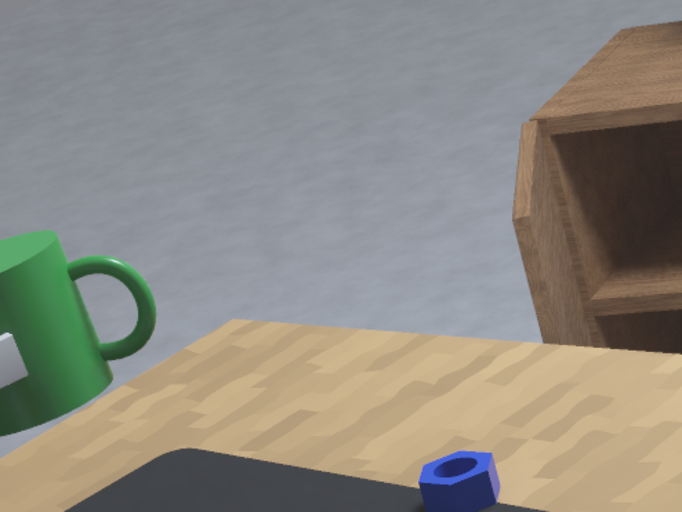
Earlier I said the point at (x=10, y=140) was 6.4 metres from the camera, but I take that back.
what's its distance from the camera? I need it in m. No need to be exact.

5.9

